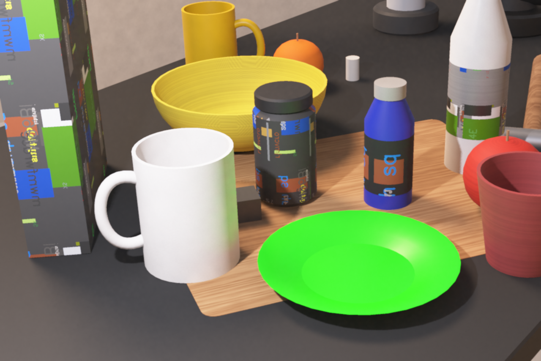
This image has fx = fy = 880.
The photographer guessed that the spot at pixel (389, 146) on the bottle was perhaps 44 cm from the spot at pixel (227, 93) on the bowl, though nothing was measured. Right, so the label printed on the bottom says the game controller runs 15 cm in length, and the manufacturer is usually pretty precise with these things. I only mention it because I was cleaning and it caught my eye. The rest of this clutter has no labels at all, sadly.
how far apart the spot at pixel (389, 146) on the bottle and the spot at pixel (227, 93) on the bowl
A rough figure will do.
About 32 cm apart.
